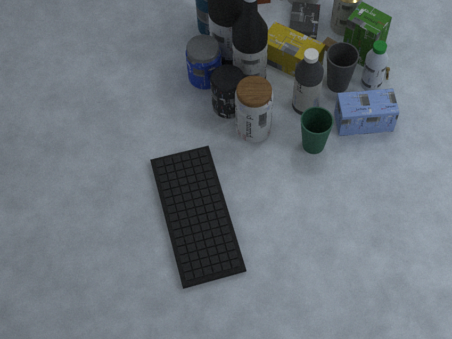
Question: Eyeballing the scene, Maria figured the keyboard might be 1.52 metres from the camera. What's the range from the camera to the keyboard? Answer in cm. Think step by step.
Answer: True span ≈ 12.9 cm
Endpoints: (166, 224), (227, 207)
Span in the image = sqrt((227 - 166)^2 + (224 - 207)^2) = 63 px
Focal length ≈ 730 px
Distance = focal length * true span / span in the image = 730 * 12.9 / 63 = 149.5 cm
